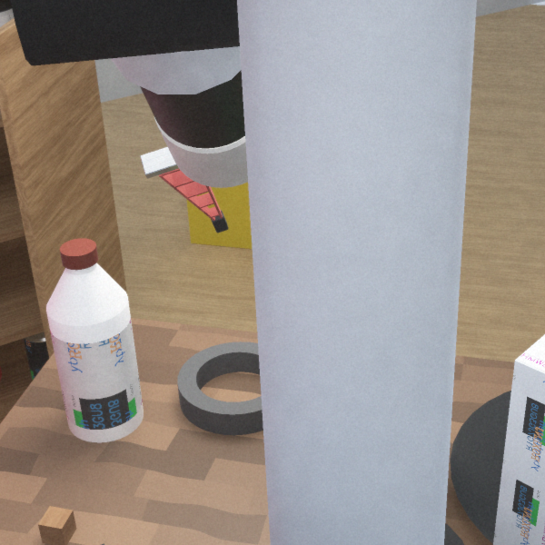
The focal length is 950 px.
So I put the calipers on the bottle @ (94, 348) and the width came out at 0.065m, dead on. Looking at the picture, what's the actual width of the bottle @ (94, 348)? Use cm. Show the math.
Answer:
Real size = 6.5 cm (from the question)
So the width is 6.5 cm.
